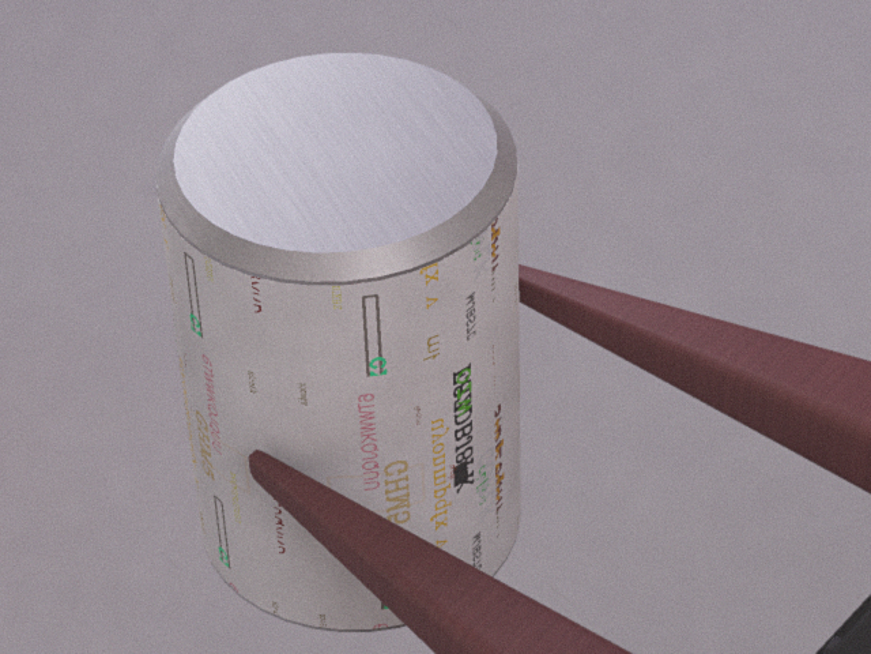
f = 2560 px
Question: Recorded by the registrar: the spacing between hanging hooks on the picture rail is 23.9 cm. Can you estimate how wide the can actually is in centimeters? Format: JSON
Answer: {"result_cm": 7.2}

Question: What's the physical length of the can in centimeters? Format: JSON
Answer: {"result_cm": 12.6}

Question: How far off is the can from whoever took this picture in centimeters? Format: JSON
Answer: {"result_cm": 50.3}

